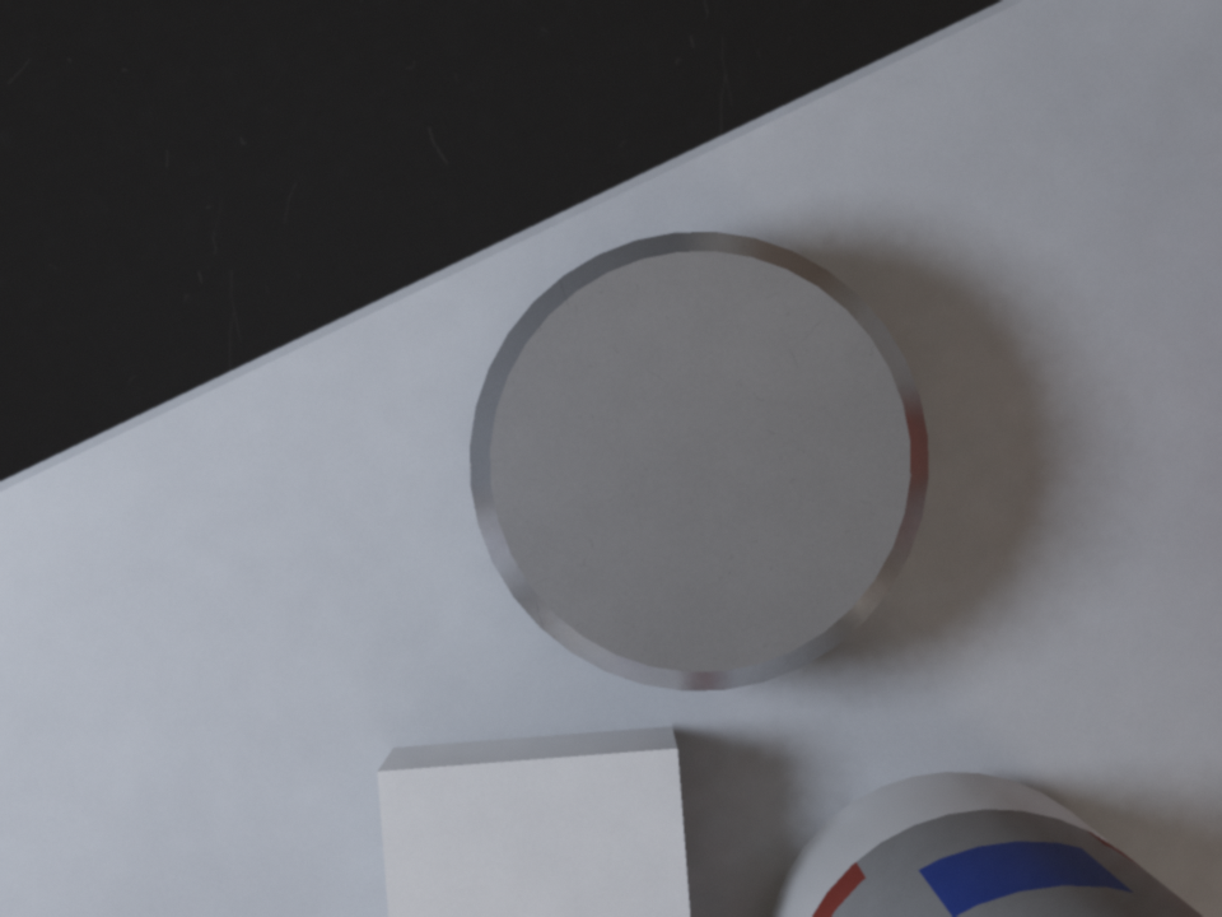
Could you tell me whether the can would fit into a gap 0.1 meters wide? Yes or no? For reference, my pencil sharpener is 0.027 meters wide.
Yes.
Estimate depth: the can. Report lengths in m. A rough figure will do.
0.36 meters.
